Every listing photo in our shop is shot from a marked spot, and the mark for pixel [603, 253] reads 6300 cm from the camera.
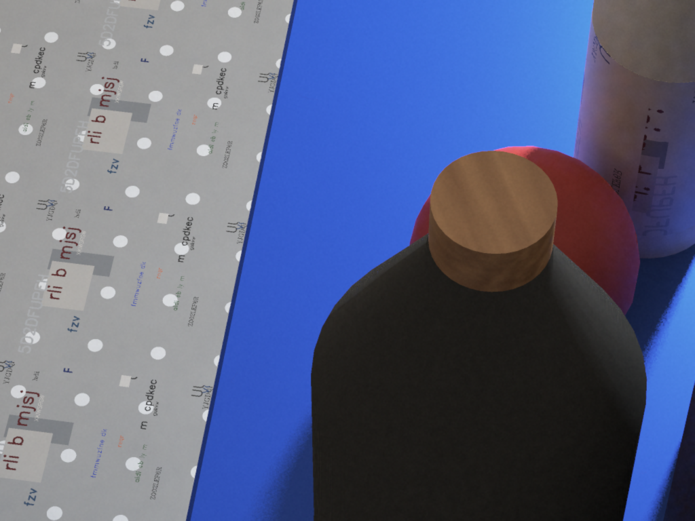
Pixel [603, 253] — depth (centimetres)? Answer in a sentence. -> Roughly 86 cm. The 6300 cm figure must have the wrong number or unit.
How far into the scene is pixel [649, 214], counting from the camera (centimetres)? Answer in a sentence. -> I'd say 92 cm.
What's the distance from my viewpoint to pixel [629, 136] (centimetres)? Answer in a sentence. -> It's about 88 cm away.
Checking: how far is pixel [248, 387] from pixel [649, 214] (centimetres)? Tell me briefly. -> Straight line: 16 cm.
